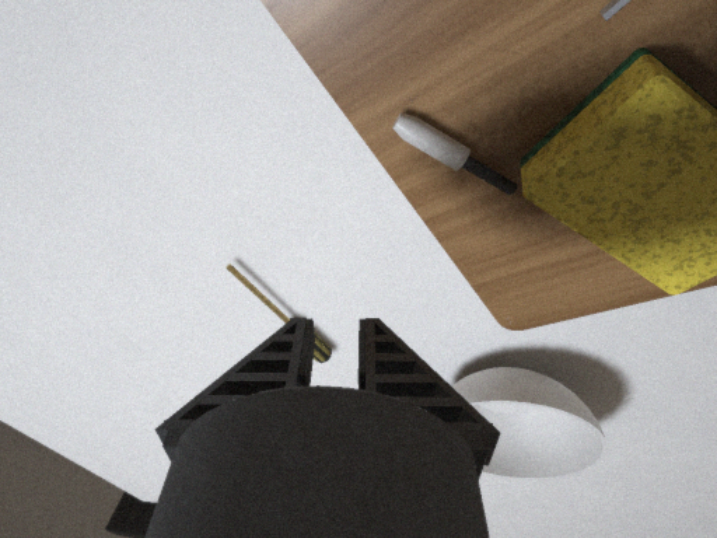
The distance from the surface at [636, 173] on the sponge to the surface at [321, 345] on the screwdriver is 9 in.
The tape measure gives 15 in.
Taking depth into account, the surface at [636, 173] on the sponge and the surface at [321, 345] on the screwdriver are 15 in apart.
